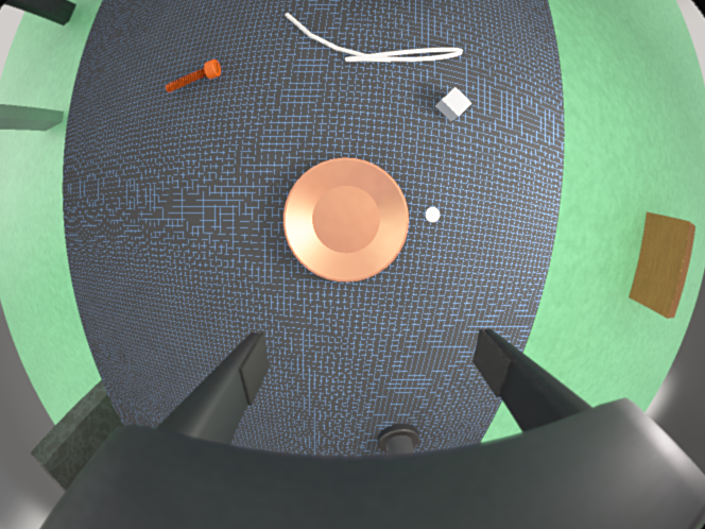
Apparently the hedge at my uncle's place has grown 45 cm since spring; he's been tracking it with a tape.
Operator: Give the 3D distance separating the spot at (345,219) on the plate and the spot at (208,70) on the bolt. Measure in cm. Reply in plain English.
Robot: Somewhere around 31.6 cm.
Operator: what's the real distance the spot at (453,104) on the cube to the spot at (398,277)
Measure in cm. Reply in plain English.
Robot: Straight line: 26.7 cm.
